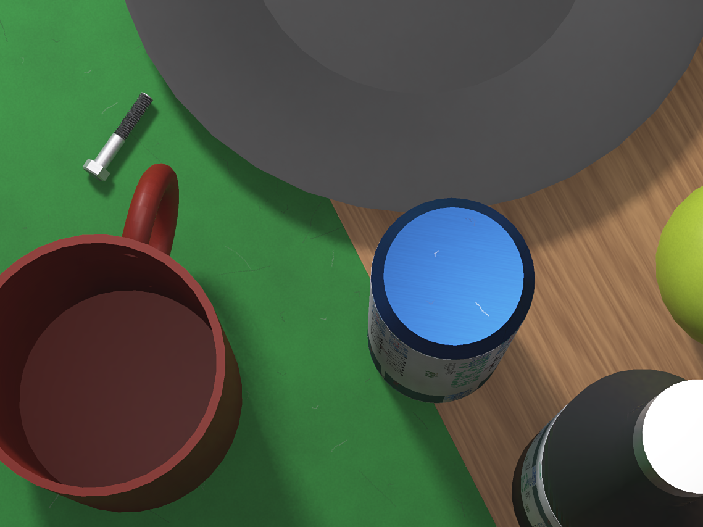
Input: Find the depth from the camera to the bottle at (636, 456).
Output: Roughly 50.5cm.
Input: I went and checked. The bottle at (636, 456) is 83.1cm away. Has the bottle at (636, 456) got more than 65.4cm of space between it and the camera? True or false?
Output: True.
